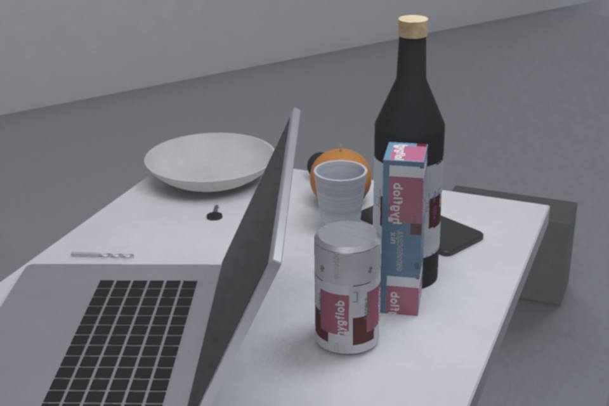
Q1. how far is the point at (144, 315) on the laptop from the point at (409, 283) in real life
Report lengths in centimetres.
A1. Around 28.3 cm

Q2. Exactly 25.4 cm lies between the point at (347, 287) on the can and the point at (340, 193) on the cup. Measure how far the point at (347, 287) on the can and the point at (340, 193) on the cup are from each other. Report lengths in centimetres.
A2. 25.4 cm

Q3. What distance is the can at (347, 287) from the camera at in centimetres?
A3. Around 91 cm

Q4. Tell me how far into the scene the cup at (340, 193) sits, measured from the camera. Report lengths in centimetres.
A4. Around 114.7 cm

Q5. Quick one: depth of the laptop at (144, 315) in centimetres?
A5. Around 100 cm

